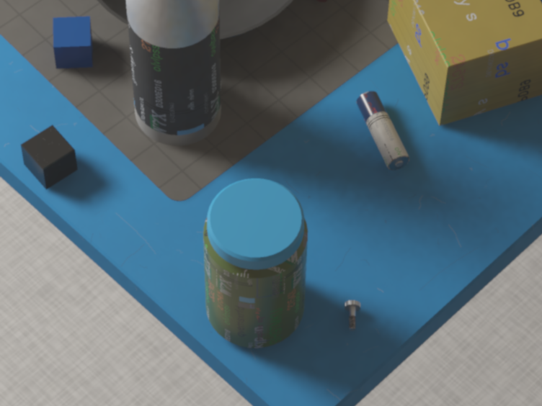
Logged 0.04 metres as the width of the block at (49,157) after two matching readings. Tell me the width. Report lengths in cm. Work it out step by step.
Physical size = 4.0 cm, as given
There's nothing to calculate: the width is 4.0 cm.
